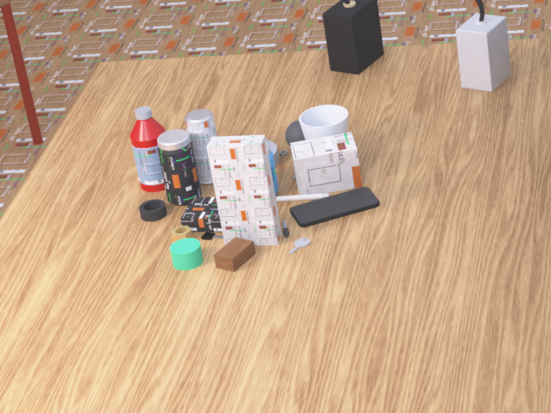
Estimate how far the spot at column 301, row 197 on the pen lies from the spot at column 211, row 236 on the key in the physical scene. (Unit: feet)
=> 0.6
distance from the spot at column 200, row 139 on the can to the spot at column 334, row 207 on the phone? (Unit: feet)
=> 0.9
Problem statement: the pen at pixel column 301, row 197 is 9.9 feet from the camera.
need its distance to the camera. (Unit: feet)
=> 9.9
